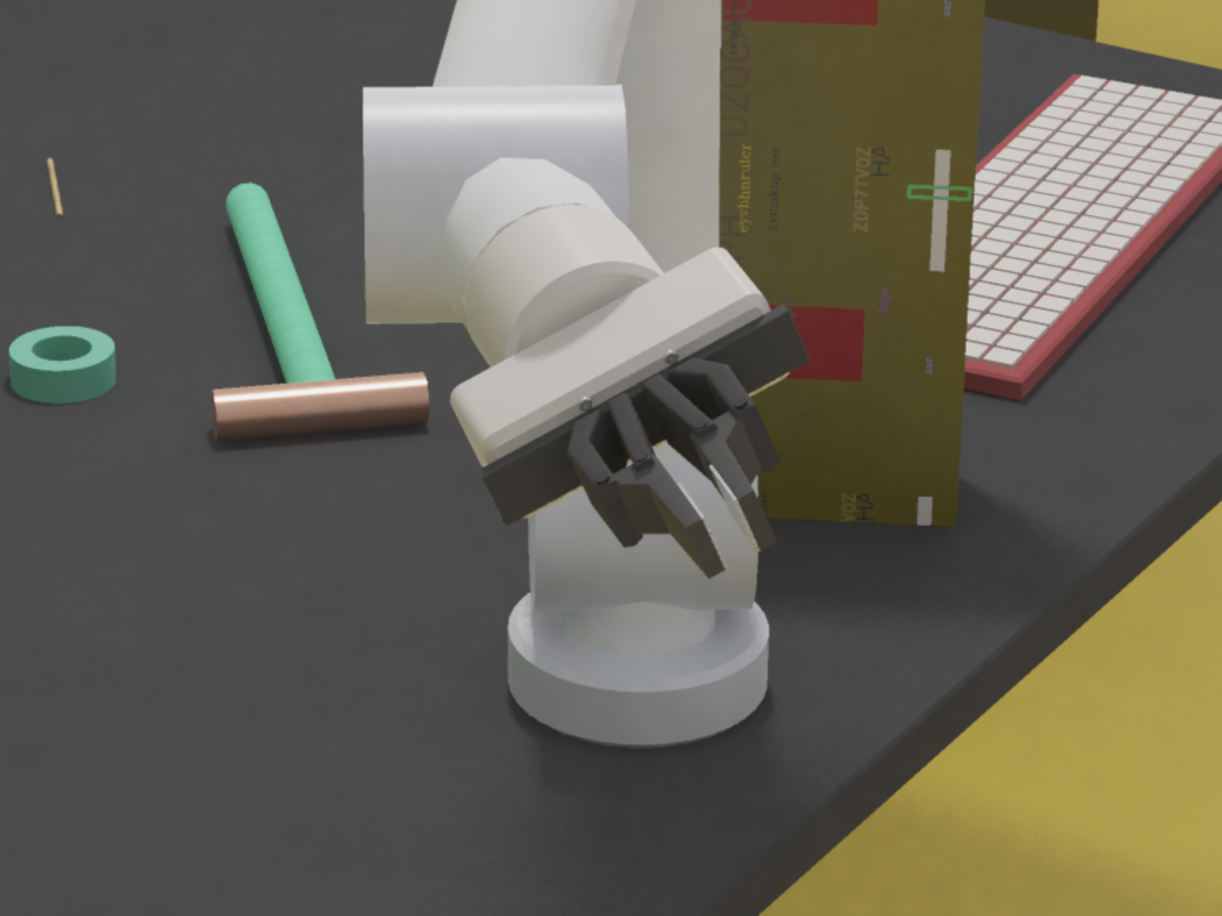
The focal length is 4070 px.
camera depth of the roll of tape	213cm
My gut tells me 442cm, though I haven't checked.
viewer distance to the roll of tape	213cm
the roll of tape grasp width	5cm
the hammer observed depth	214cm
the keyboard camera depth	233cm
